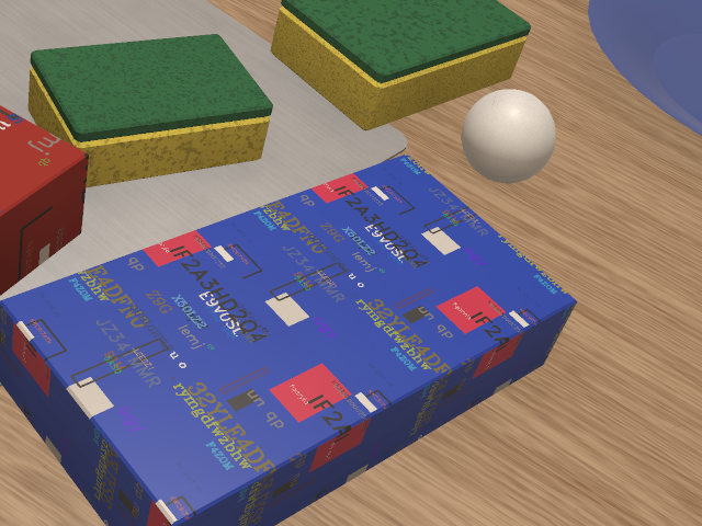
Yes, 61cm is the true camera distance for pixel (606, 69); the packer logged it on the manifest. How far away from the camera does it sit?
61cm
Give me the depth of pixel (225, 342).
33.8cm
